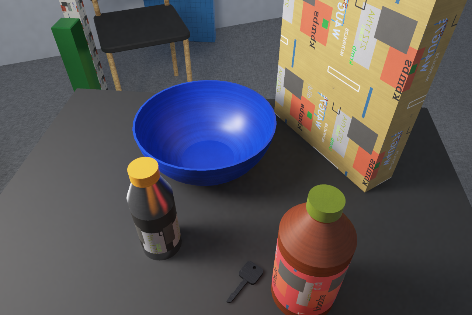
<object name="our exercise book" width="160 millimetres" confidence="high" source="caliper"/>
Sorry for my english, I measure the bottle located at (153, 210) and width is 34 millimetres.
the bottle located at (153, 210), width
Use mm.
34 millimetres.

